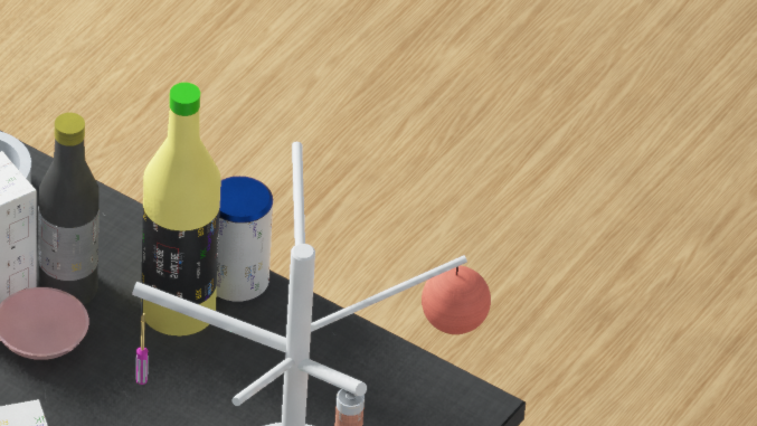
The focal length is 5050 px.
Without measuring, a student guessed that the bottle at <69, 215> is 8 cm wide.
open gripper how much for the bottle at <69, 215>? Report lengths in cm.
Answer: roughly 6 cm
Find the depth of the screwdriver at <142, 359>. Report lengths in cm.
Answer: Depth: 490 cm.
